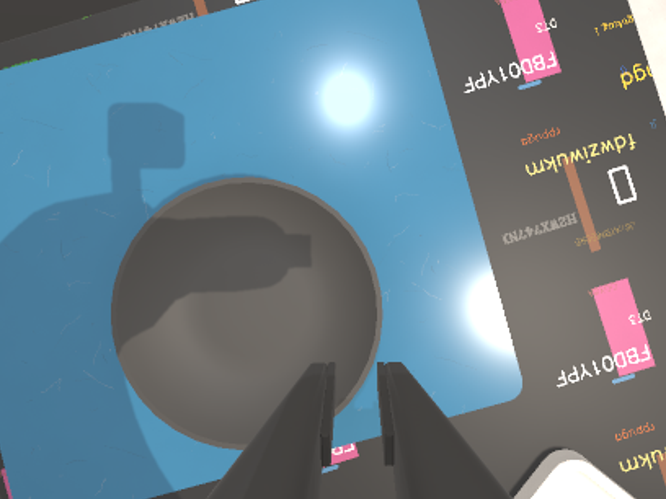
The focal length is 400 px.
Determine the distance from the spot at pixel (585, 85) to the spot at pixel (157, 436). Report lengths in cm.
About 33.4cm.
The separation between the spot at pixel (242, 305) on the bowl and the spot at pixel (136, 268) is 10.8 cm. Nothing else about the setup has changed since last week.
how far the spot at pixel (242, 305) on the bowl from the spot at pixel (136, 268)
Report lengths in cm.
10.8cm.
